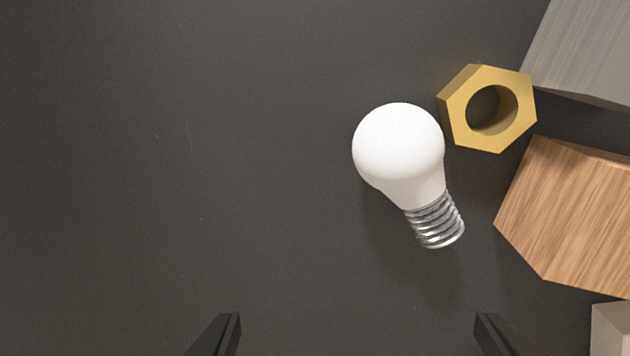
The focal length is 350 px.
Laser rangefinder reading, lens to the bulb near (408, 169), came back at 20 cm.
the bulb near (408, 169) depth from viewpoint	20 cm
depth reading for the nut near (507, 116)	22.6 cm
